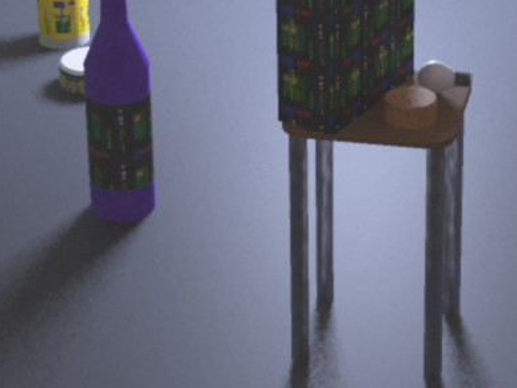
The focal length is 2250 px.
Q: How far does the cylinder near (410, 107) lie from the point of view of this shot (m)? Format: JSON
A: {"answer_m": 2.17}
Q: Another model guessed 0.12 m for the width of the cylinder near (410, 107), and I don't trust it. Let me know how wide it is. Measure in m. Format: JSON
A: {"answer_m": 0.05}
